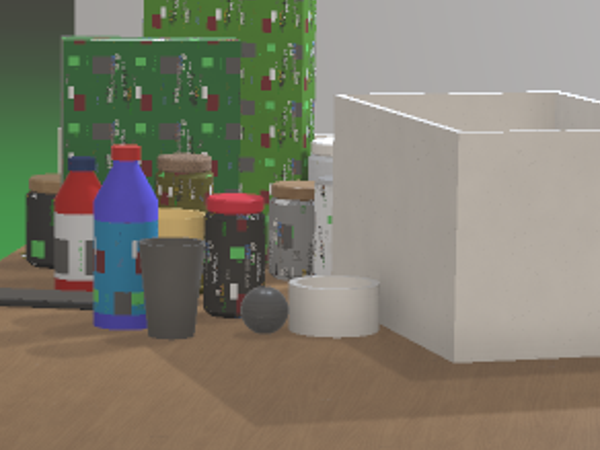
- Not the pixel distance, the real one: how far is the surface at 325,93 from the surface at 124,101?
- 459 cm
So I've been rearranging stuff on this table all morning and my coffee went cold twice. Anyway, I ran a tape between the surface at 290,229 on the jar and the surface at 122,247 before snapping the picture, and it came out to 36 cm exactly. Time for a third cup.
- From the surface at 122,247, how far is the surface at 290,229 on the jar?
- 36 cm
